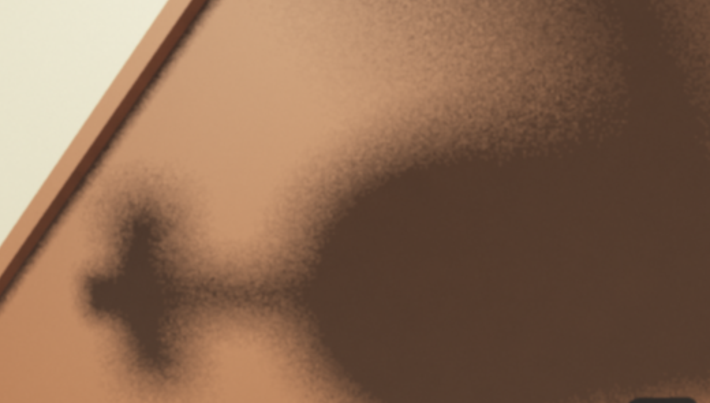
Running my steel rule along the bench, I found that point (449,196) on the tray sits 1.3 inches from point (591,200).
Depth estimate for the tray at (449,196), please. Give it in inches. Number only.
8.7
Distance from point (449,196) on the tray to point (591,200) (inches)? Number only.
1.3
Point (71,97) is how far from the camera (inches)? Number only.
8.6
